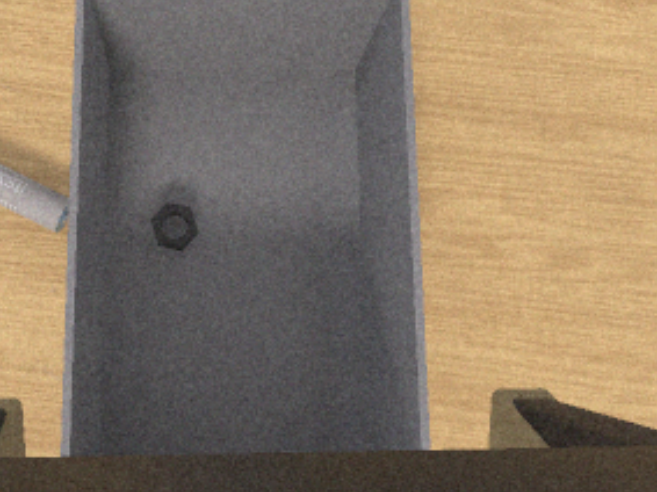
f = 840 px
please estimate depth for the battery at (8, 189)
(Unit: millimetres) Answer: approximately 301 millimetres
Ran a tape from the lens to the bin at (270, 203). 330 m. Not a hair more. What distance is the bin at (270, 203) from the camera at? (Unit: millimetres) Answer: Roughly 327 millimetres. The 330 m figure must have the wrong number or unit.
